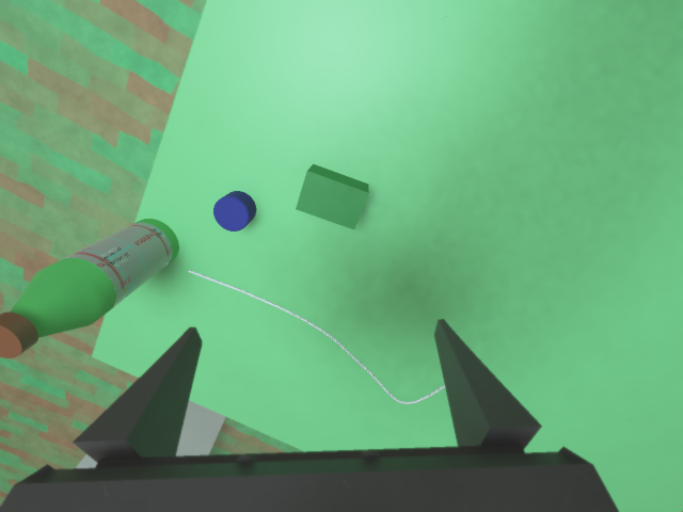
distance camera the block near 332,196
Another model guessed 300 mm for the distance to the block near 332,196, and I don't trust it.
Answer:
about 319 mm
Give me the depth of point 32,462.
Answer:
about 1738 mm
